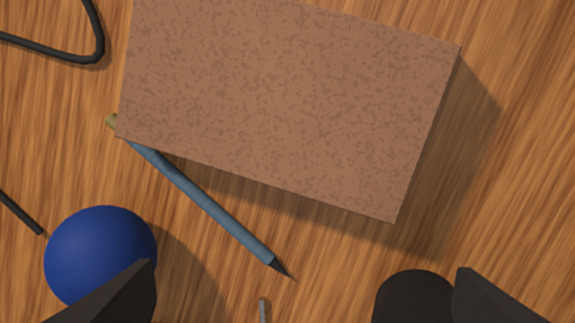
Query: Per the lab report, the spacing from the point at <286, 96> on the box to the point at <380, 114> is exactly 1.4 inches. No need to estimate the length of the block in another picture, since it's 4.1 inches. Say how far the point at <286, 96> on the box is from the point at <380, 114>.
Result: 1.4 inches
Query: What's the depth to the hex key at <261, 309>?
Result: 8.7 inches
